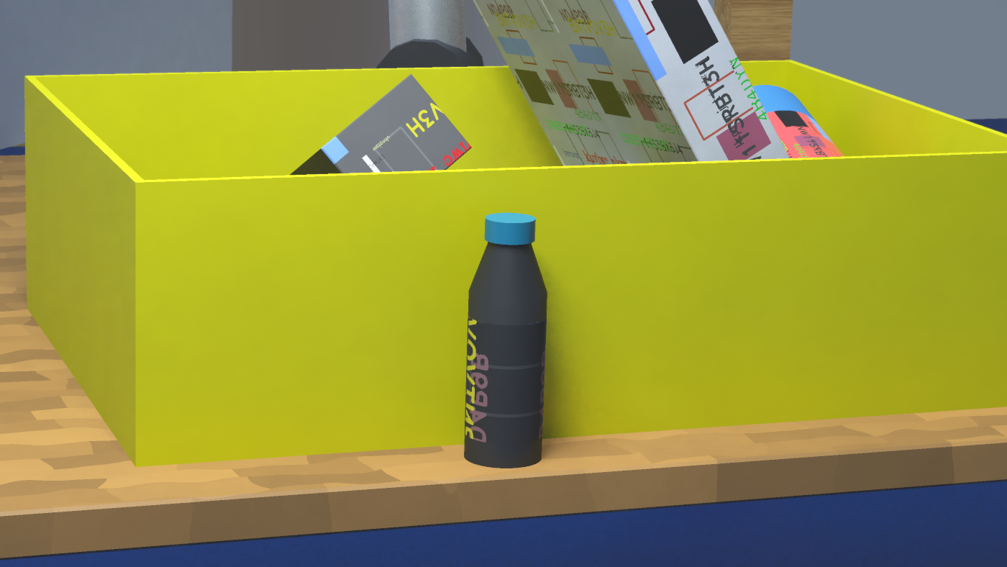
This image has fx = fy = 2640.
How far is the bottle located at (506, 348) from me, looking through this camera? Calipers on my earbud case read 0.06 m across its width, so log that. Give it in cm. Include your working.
True span ~ 4.6 cm
Edges: (467, 339), (545, 341)
Span in the image = sqrt((545 - 467)**2 + (341 - 339)**2) = 78 px
Distance = focal length * true span / span in the image = 2640 * 4.6 / 78 = 155.7 cm
